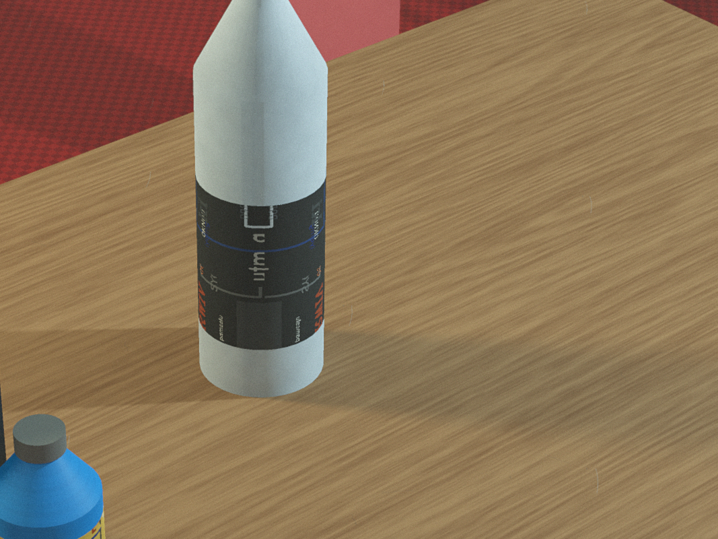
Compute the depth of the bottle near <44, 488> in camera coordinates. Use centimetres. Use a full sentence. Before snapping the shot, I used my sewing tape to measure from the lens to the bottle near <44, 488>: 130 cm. Seen from the camera, the bottle near <44, 488> lies at a depth of 130 cm.
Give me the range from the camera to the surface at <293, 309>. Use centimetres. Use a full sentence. The surface at <293, 309> has a depth from the camera of 155 cm.
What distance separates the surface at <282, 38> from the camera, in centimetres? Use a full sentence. Relative to the camera, the surface at <282, 38> sits at a depth of 146 cm.
